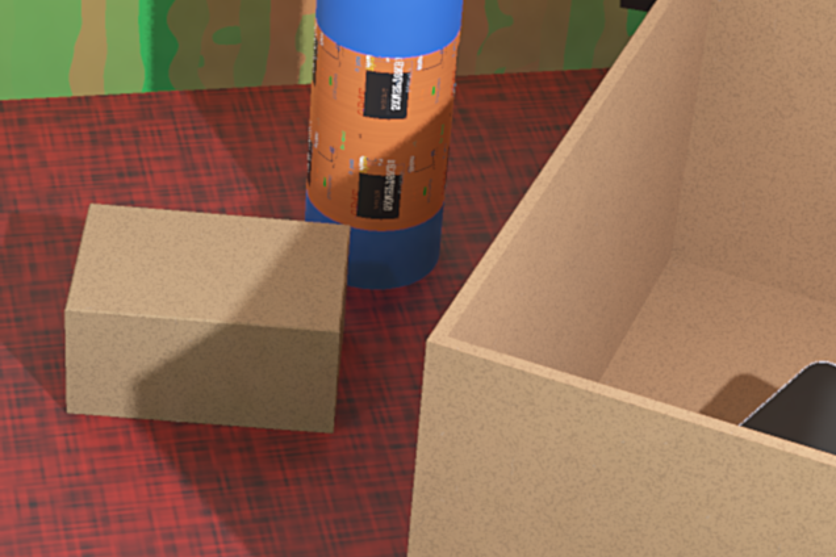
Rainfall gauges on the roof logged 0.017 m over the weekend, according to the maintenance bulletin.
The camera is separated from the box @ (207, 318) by 1.3 m.
